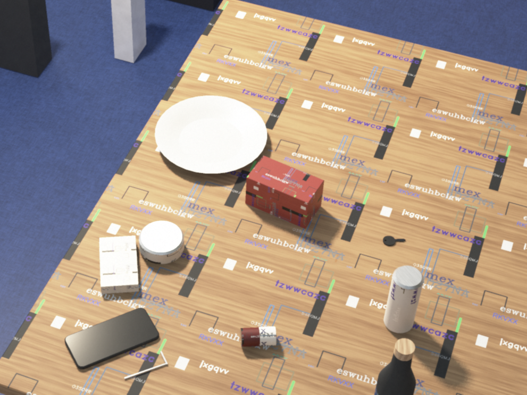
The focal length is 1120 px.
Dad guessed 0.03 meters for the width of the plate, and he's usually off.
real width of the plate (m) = 0.23
